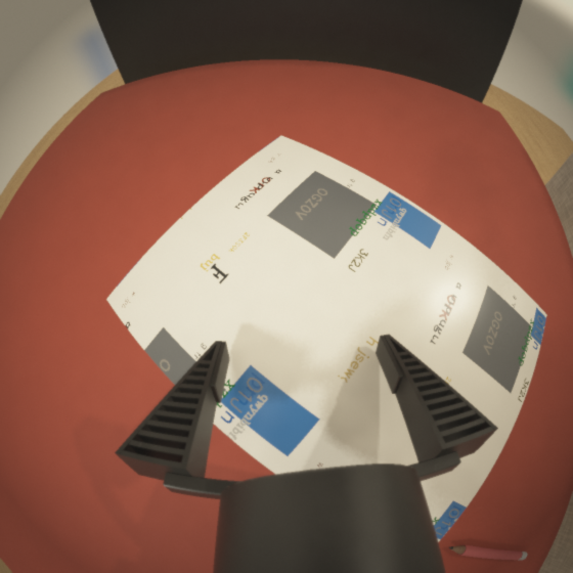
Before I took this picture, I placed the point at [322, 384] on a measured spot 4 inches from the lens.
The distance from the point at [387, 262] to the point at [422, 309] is 1 inch.
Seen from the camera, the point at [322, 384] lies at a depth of 4 inches.
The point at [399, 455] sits 3 inches from the camera.
